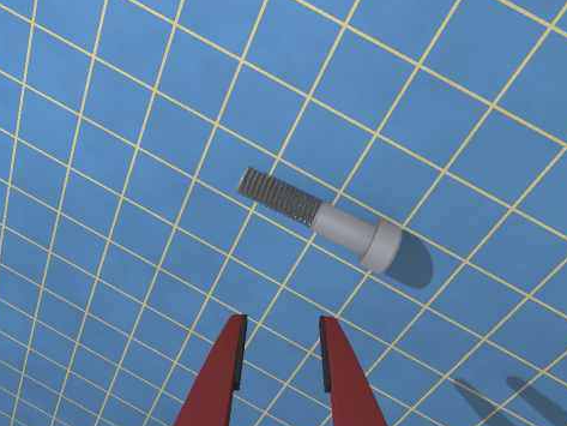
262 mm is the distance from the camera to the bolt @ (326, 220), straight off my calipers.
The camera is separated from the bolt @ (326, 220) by 262 mm.
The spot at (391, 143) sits 255 mm from the camera.
